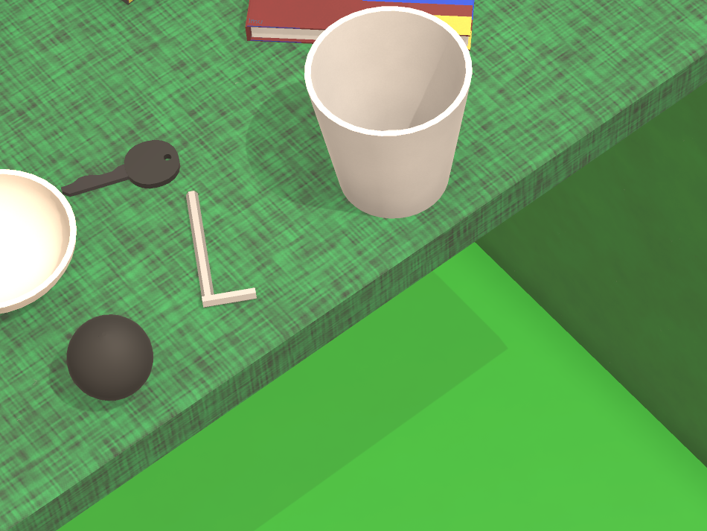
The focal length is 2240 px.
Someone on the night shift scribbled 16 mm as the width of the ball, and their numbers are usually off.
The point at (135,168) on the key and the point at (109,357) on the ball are 136 mm apart.
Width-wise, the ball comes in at 38 mm.
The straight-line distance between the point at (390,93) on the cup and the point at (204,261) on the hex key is 125 mm.
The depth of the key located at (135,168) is 1120 mm.
